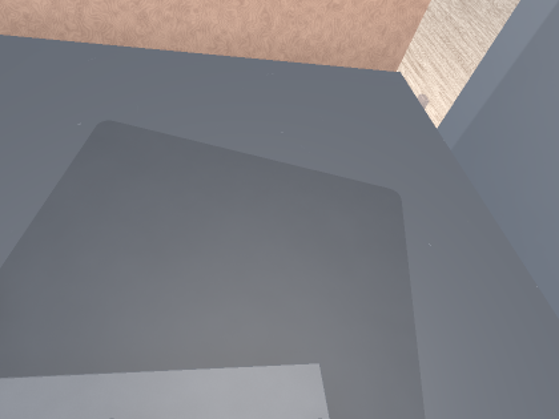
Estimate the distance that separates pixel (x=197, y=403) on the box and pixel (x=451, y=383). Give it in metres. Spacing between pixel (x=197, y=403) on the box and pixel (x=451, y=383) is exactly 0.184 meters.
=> 0.184 meters
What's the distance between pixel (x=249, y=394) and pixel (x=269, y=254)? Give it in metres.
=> 0.124 meters
